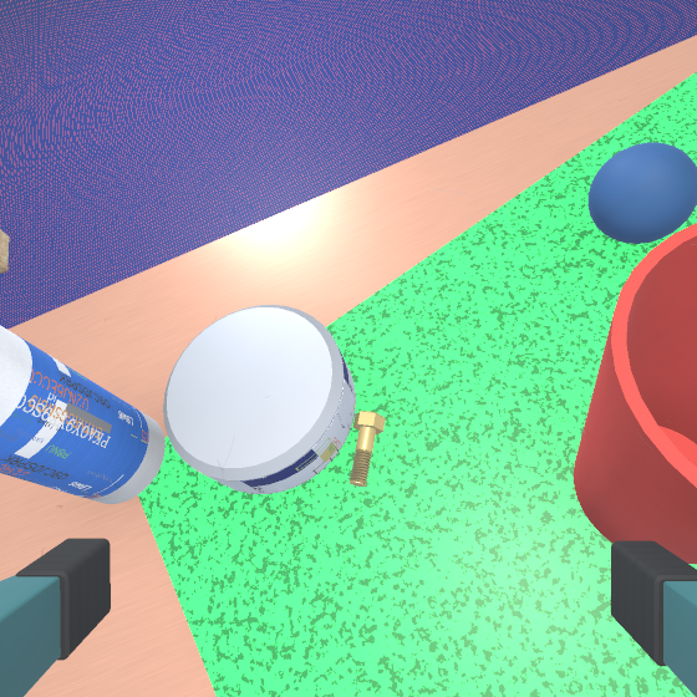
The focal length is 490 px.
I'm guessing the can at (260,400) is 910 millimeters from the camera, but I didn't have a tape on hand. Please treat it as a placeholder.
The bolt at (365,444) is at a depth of 215 millimeters.
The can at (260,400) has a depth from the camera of 208 millimeters.
